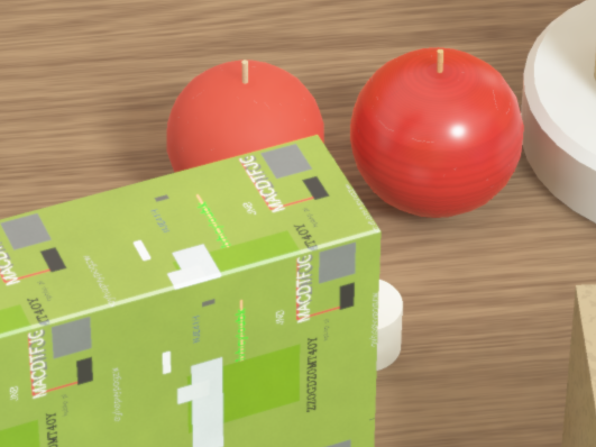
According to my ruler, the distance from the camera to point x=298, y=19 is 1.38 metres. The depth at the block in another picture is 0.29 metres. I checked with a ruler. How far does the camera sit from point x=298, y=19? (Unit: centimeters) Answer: 138 cm
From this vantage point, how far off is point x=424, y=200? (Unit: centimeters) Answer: 125.2 cm
